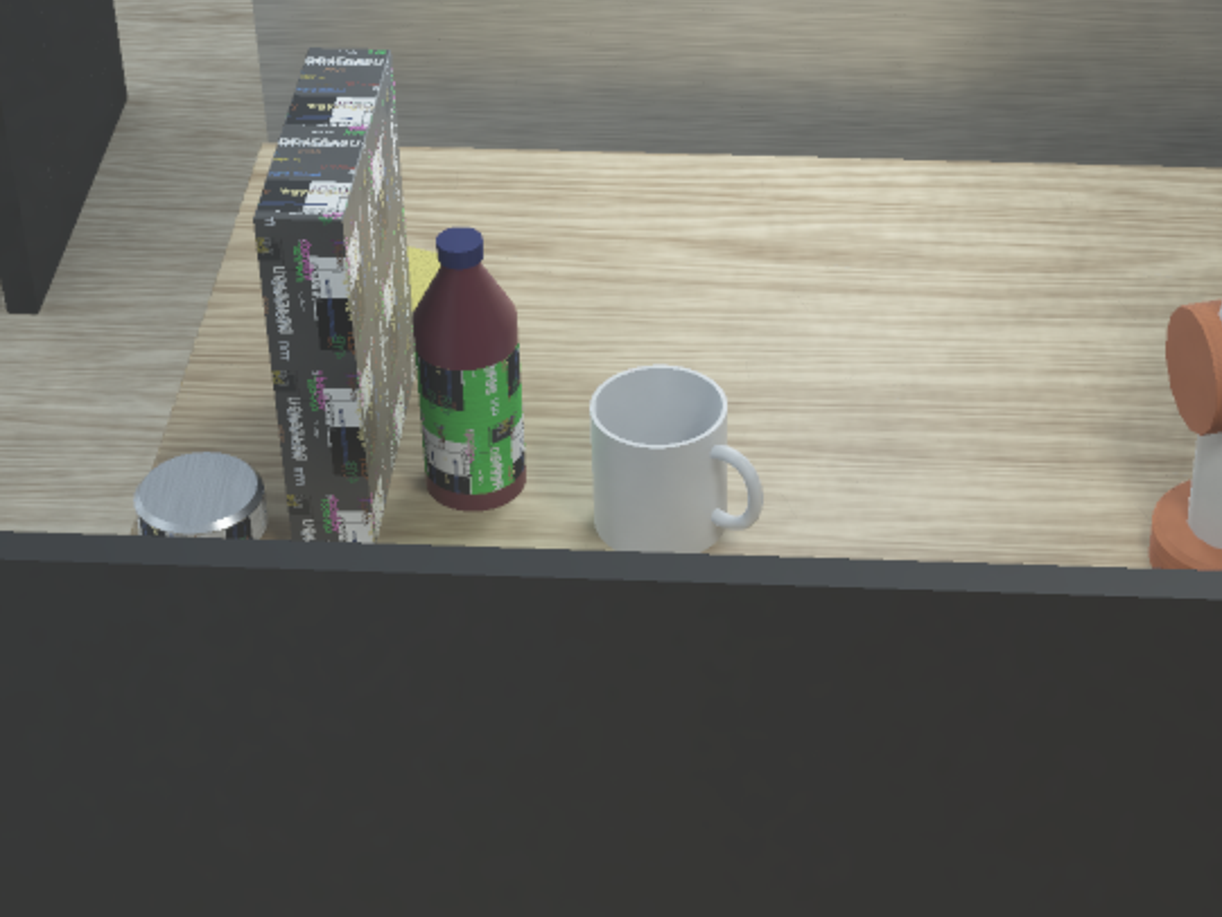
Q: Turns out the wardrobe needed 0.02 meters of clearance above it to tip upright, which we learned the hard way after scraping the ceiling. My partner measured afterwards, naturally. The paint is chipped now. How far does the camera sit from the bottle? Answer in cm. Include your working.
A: Physical size: about 6.4 cm
Edge pixels: (418, 372), (518, 365)
Size in pixels = sqrt((518 - 418)^2 + (372 - 365)^2) = 100 px
Focal length: about 2940 px
Depth = focal length * physical size / size in pixels = 2940 * 6.4 / 100 = 188.2 cm
